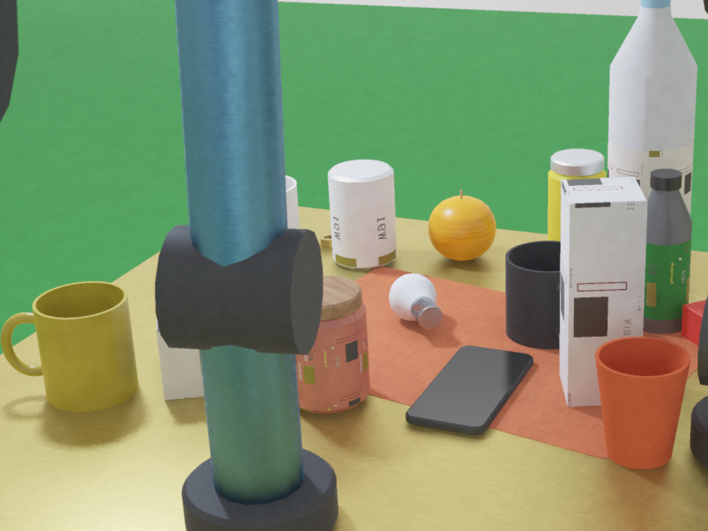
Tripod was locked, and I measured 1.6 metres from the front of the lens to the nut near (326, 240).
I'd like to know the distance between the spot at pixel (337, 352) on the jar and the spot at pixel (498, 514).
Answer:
It comes to 0.223 metres.
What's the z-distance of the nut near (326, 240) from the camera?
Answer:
It's 1.6 metres away.
